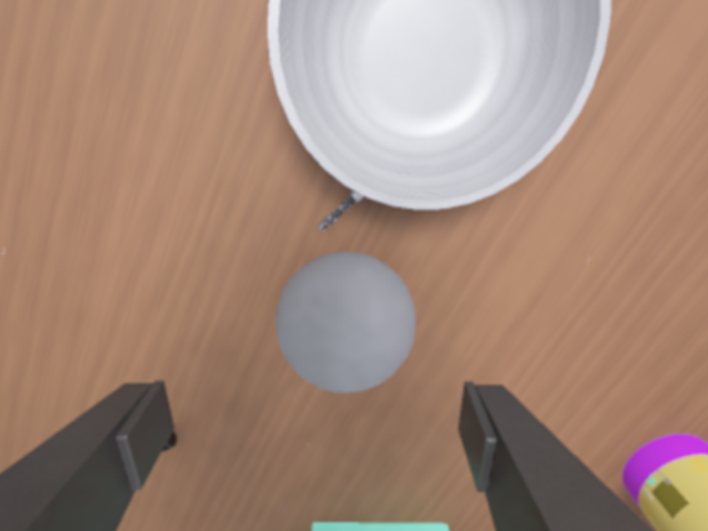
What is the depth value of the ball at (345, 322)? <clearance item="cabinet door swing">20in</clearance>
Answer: 5.6in
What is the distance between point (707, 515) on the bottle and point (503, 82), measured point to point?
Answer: 8.7in
